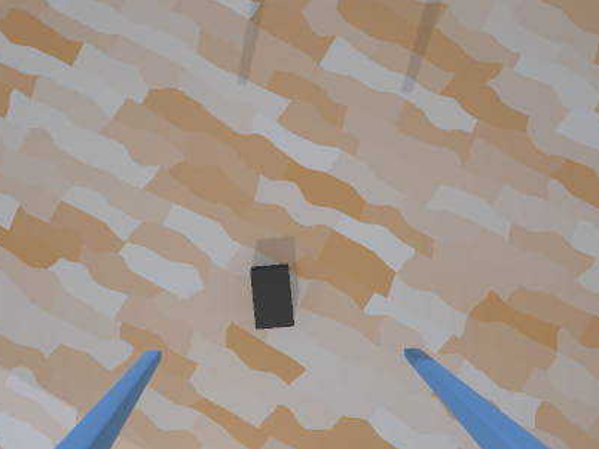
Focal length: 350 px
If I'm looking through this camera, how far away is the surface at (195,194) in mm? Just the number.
256
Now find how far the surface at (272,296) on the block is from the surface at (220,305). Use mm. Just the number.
44
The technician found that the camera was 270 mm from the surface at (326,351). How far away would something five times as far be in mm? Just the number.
1350
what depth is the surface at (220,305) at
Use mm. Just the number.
262
